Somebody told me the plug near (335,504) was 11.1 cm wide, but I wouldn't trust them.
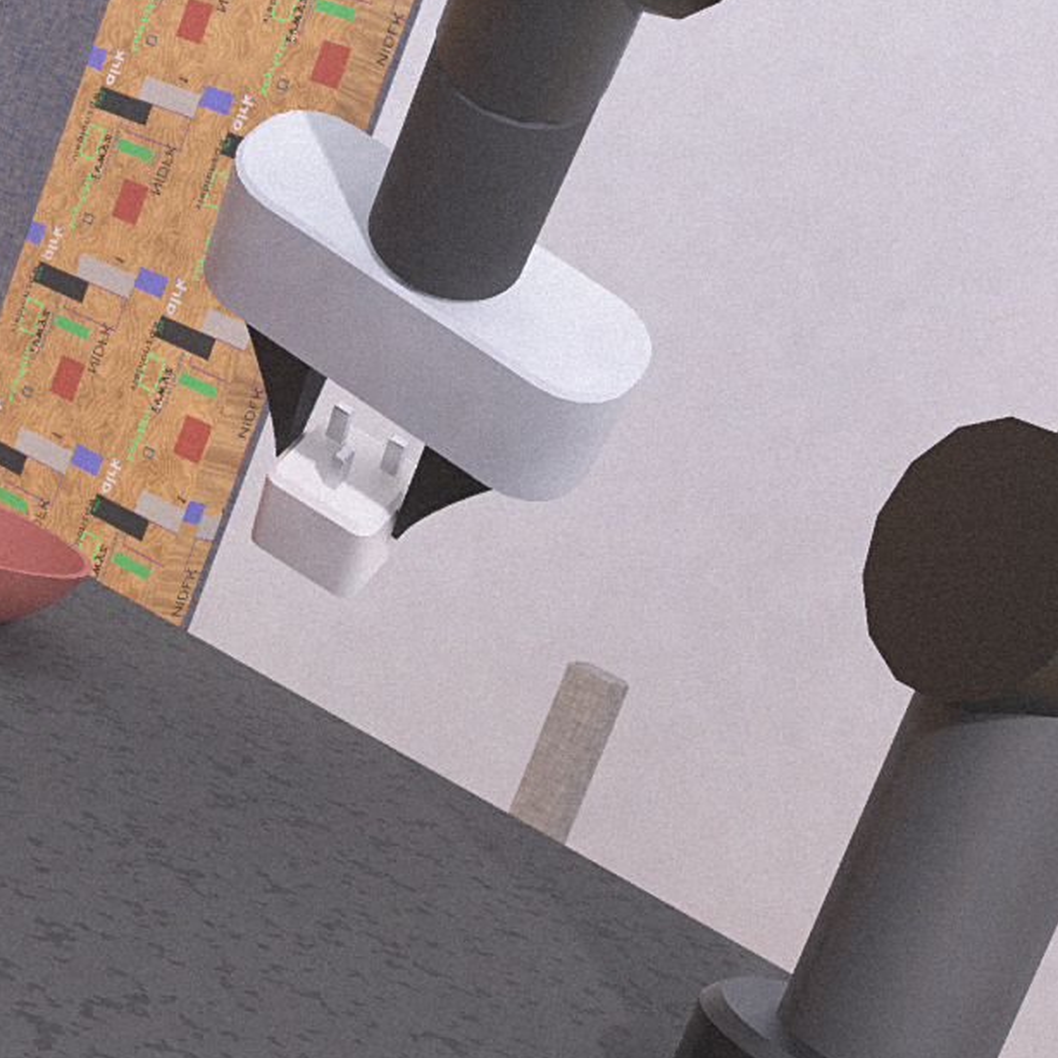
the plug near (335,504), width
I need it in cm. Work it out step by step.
Distance ≈ 79.1 cm
Opposite edges: (276, 458), (401, 538)
Size in the image = √((401 − 276)² + (538 − 458)²) = 148 px
Focal length ≈ 2360 px
Actual size = distance × size in the image ÷ focal length = 79.1 × 148 ÷ 2360 = 5.0 cm
